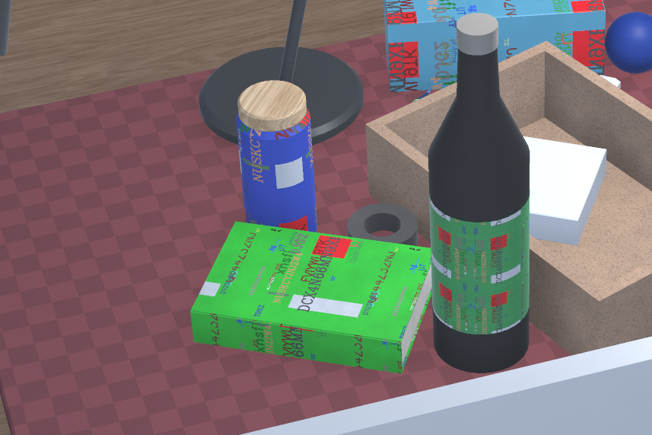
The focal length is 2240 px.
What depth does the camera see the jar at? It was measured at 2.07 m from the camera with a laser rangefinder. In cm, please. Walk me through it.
Depth ≈ 207.0 cm (as stated)
No estimate is needed, so the answer is 207.0 cm.
